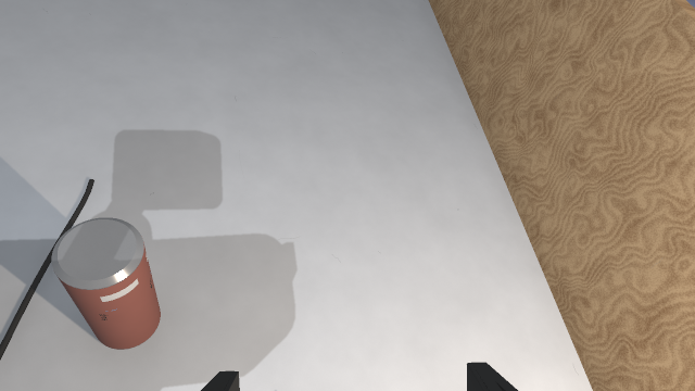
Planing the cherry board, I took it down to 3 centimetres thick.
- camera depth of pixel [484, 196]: 59 centimetres
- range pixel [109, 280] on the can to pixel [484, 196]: 48 centimetres
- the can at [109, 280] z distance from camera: 26 centimetres
